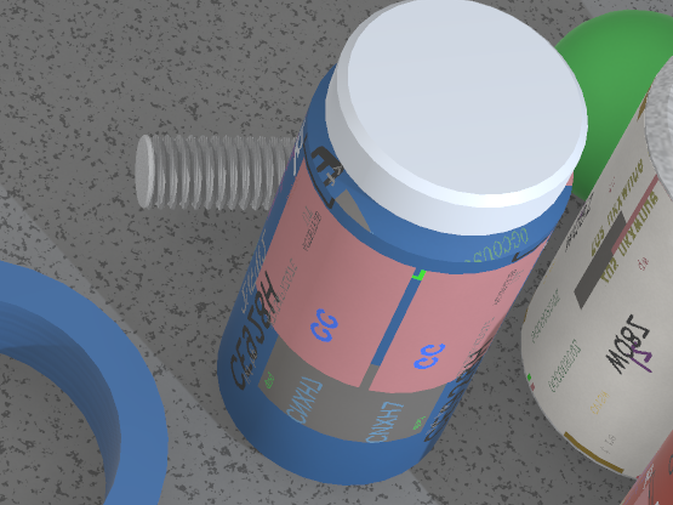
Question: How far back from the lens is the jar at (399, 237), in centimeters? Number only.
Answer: 54.2

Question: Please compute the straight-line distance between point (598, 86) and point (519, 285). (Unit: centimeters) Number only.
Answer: 10.9

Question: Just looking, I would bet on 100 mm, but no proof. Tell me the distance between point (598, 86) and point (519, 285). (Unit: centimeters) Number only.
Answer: 10.9

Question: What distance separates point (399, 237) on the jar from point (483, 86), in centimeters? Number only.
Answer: 3.8

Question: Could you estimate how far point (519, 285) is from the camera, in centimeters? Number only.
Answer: 57.4

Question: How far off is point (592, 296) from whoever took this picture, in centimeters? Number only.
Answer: 61.9

